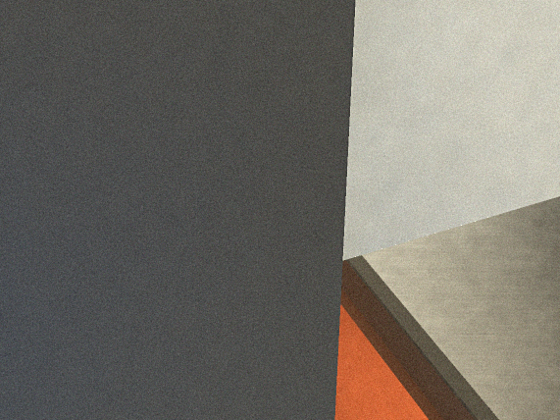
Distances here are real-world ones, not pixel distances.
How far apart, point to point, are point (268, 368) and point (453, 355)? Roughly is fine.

49 cm

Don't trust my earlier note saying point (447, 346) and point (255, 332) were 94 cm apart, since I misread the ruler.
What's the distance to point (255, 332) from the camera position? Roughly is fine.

34 cm

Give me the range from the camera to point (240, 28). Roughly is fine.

27 cm

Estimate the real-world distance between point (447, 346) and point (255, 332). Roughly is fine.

51 cm

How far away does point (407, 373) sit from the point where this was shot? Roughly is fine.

62 cm

